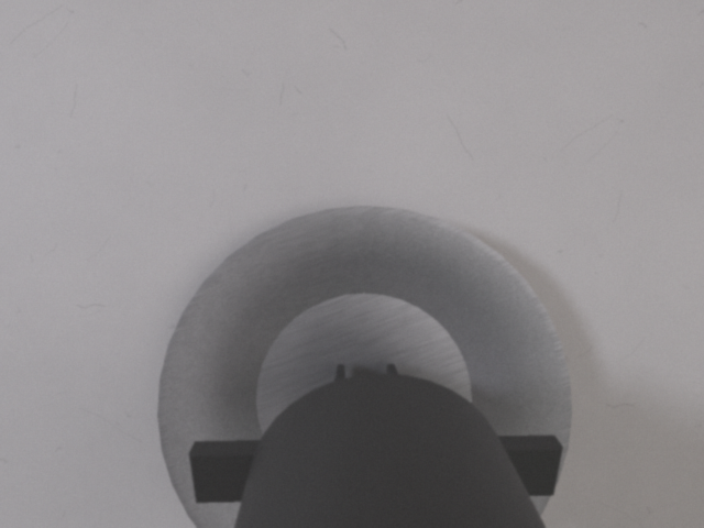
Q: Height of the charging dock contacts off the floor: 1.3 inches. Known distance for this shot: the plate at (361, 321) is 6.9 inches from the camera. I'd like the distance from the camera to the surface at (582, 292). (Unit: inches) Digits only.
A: 7.1
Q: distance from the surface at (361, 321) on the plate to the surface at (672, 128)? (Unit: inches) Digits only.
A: 6.4
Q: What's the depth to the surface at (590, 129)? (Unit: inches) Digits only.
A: 6.9
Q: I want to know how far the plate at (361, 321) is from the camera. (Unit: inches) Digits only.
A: 6.9
